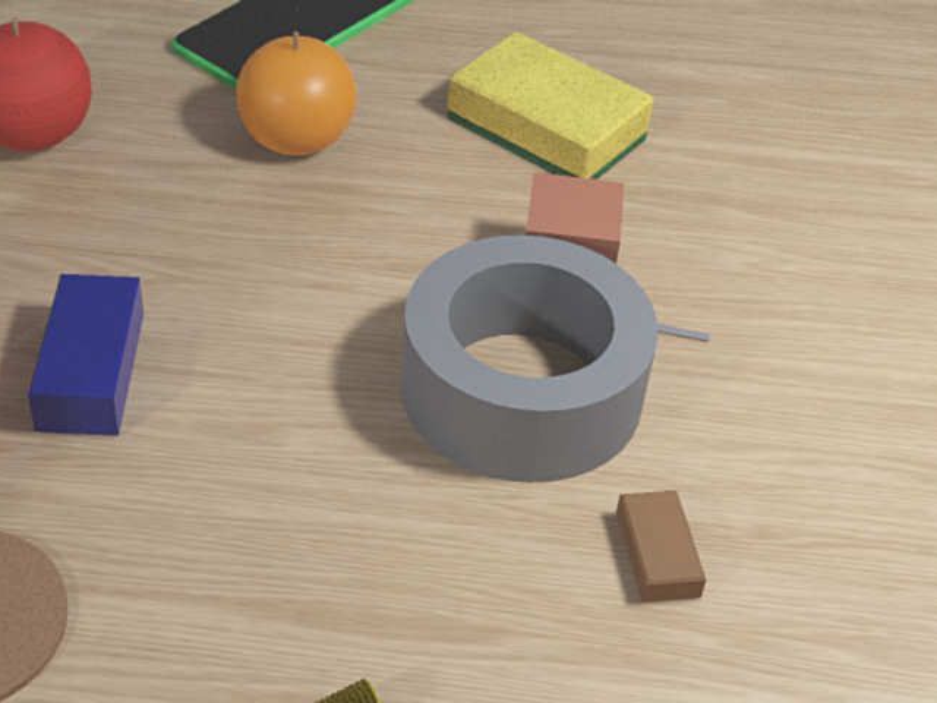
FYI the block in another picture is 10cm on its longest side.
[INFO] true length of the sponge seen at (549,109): 10.6cm.
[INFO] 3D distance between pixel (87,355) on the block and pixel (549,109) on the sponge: 30.1cm.
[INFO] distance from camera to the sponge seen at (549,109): 84.1cm.
